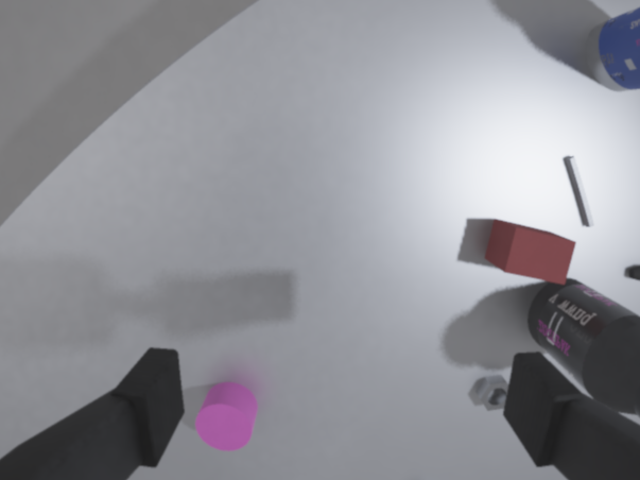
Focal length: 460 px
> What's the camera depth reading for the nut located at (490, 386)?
0.256 m
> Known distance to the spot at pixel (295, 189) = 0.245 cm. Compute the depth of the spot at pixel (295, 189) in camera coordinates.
It looks closer to 0.245 m, so I'd double-check that 0.245 cm.
